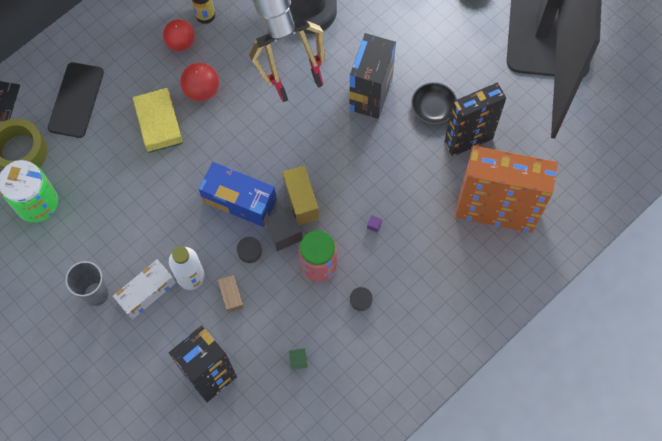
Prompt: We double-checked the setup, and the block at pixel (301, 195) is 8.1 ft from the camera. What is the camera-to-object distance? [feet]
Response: 8.1 ft

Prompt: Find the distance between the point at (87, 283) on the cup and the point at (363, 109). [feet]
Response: 2.5 ft

